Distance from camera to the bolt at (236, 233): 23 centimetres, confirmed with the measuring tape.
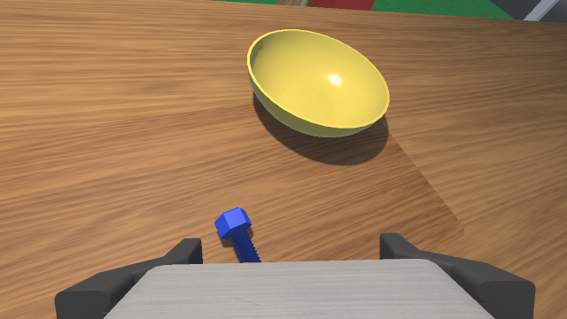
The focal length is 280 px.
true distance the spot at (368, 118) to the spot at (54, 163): 32.2 centimetres
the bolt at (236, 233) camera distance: 23 centimetres
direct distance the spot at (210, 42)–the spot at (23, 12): 22.3 centimetres
